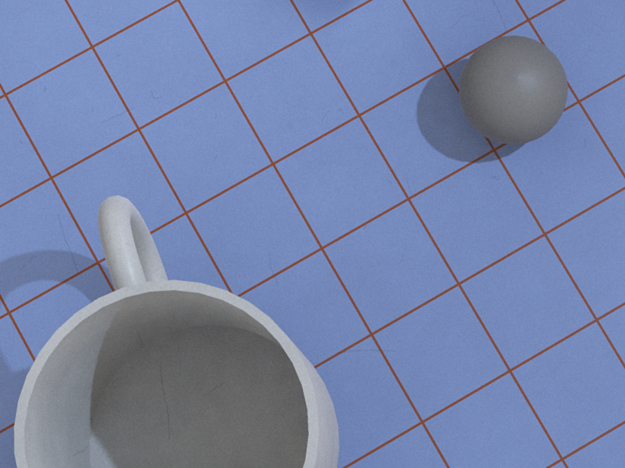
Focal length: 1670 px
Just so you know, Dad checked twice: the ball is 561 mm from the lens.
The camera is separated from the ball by 561 mm.
